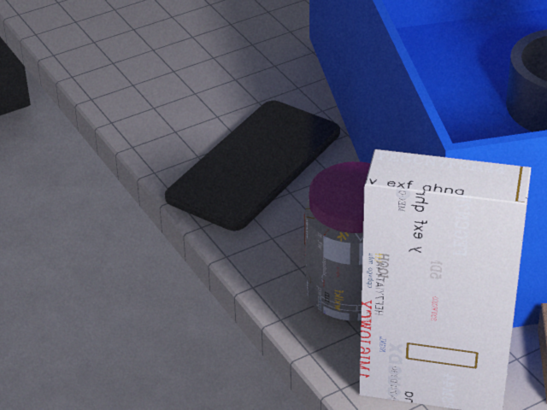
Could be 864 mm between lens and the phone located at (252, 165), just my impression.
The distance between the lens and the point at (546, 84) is 1196 mm.
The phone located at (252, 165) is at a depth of 1192 mm.
